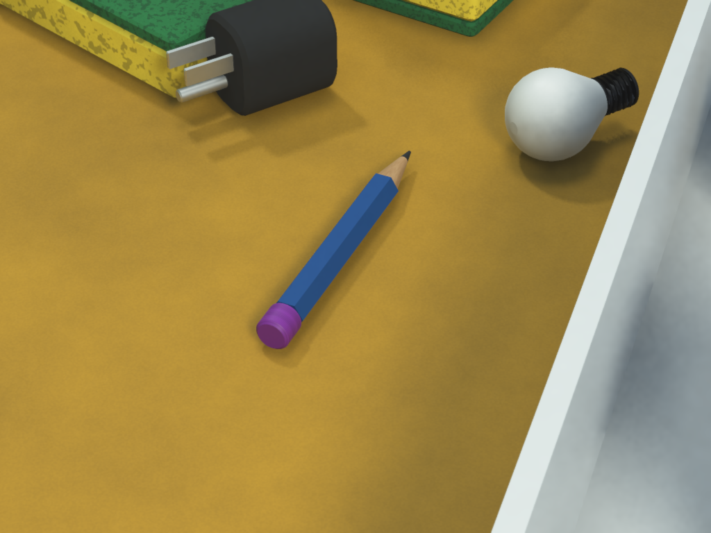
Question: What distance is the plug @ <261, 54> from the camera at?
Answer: 58.4cm

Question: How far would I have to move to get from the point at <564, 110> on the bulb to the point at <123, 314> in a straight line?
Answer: 15.7cm

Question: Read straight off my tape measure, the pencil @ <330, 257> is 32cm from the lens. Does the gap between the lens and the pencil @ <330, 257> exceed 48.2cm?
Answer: nope

